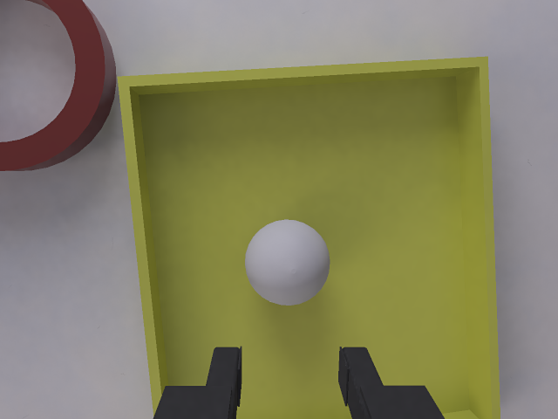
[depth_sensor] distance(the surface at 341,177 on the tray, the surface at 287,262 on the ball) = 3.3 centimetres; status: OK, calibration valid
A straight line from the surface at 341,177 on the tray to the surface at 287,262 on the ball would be 3.3 centimetres long.
